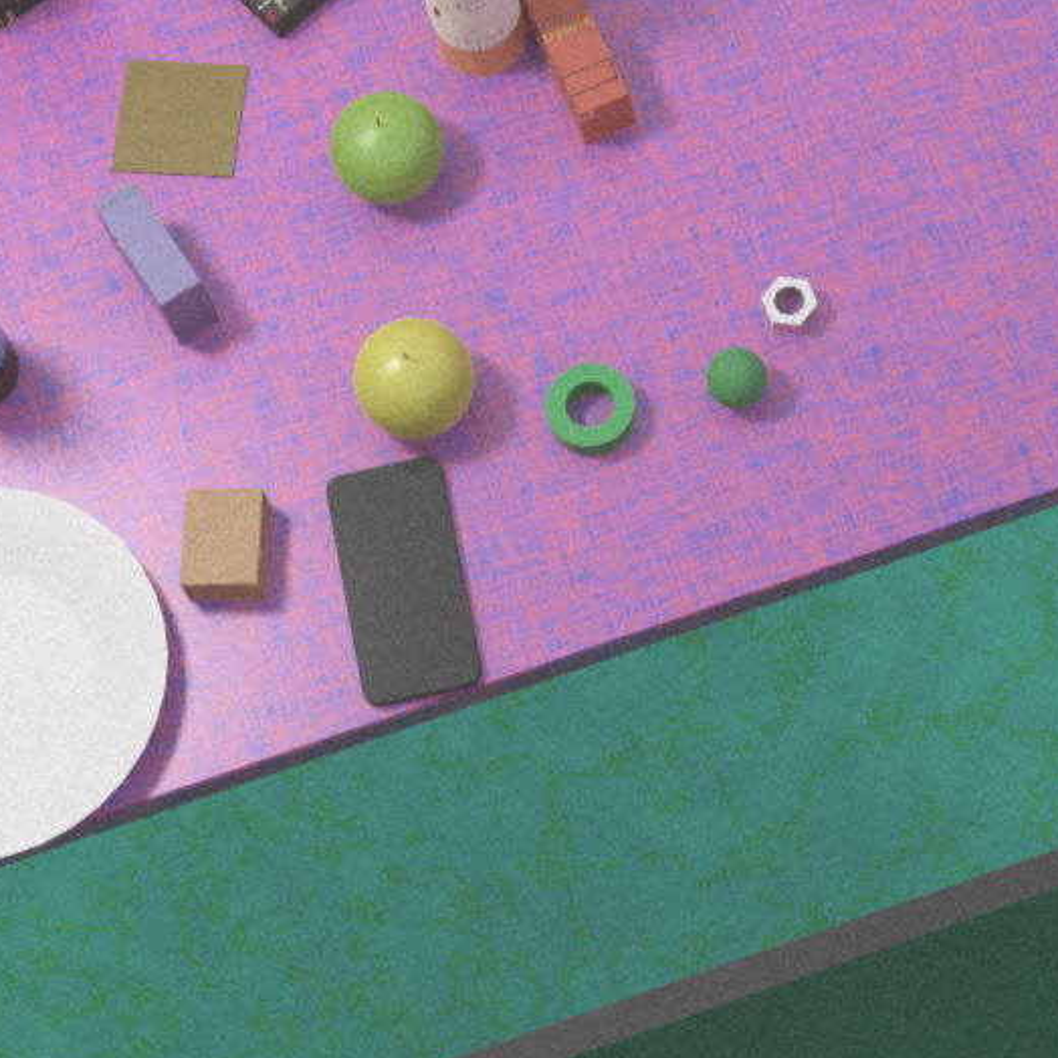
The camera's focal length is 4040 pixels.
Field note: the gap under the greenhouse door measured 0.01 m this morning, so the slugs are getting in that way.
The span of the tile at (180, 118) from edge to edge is 0.08 m.
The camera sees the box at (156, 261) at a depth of 2.62 m.
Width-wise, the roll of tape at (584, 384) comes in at 0.06 m.
